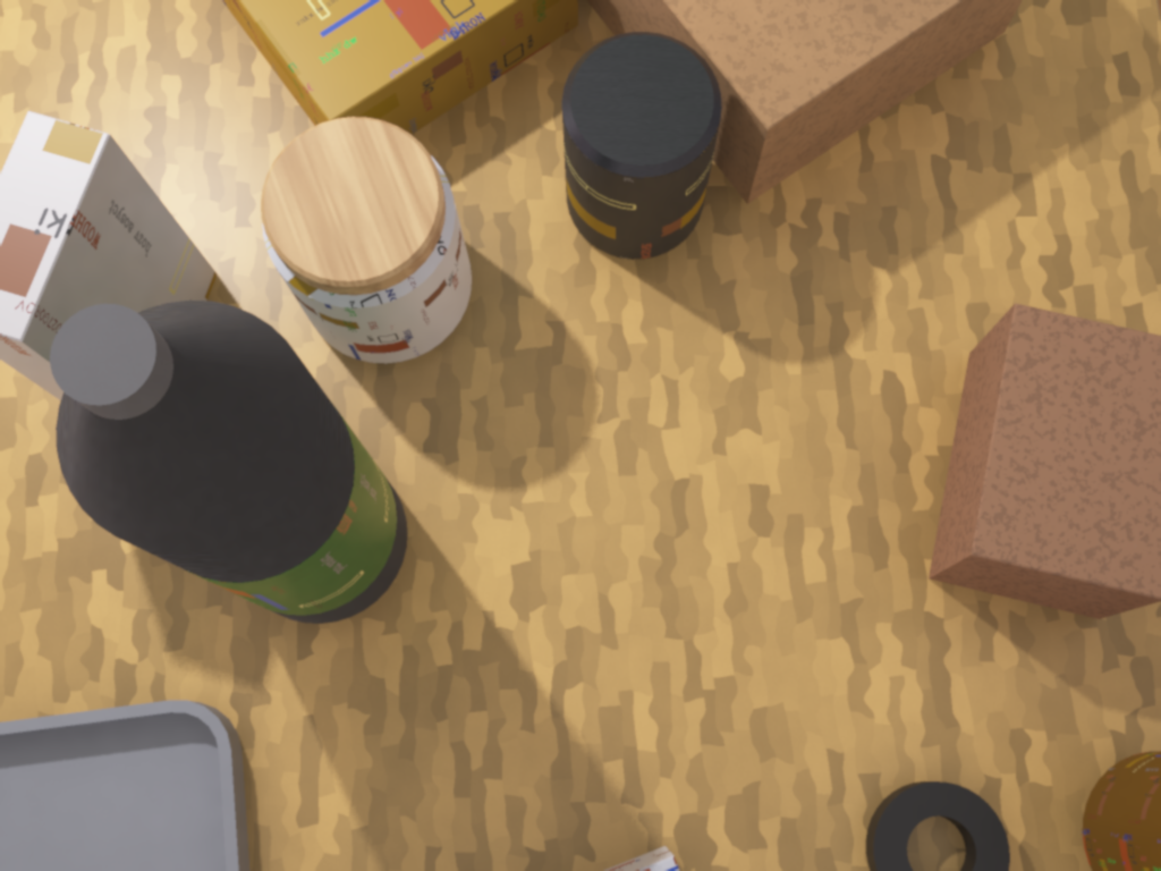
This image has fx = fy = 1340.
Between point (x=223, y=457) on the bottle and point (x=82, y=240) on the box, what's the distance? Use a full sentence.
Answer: Measured point to point, point (x=223, y=457) on the bottle and point (x=82, y=240) on the box are 7.4 inches apart.
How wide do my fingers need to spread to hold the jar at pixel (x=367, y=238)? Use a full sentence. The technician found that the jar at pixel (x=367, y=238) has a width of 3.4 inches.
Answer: In reality, the jar at pixel (x=367, y=238) is 3.4 inches wide.
